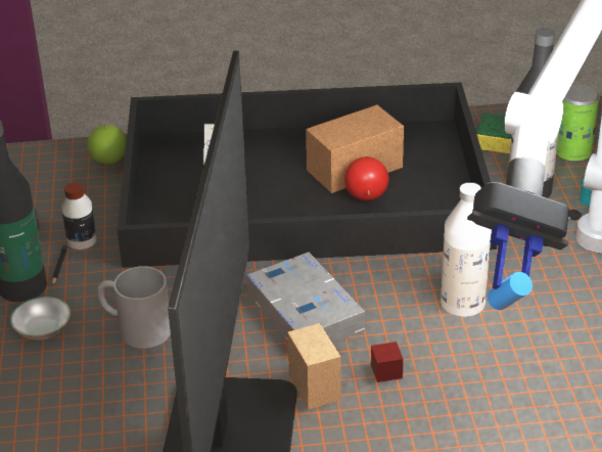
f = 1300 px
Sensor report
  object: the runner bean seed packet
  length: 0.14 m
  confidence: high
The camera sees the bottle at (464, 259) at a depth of 1.9 m.
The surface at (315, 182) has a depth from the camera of 2.25 m.
